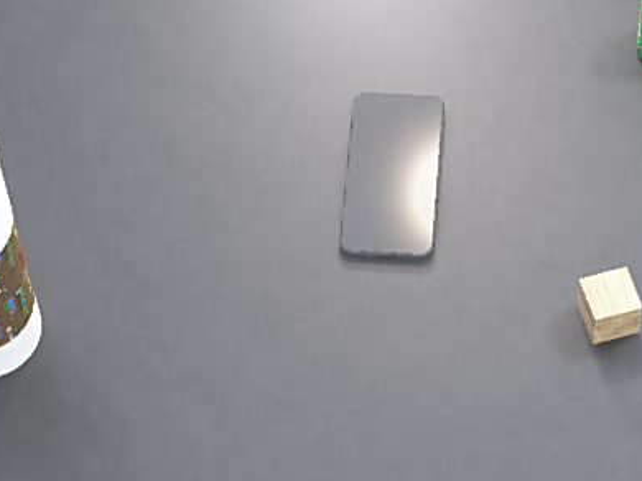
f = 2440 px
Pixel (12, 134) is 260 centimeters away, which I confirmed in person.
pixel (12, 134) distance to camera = 260 centimeters.
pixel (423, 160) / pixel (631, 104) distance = 23 centimeters.
